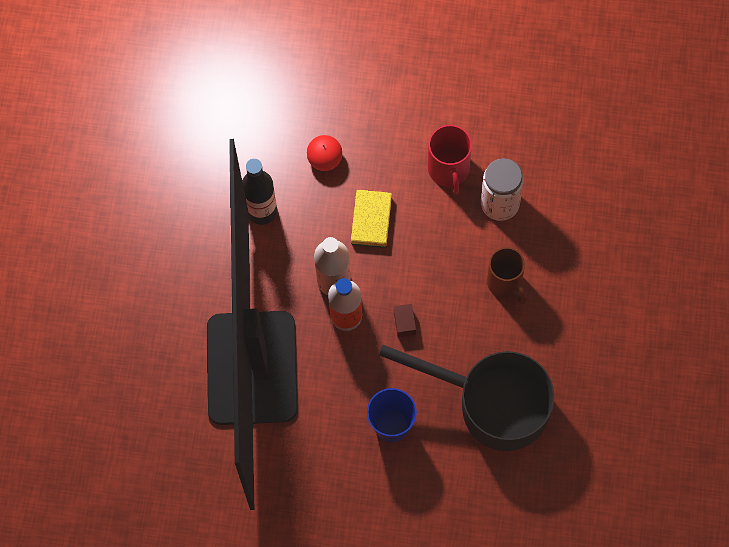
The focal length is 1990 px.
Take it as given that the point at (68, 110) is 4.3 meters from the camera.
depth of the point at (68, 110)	4.3 meters
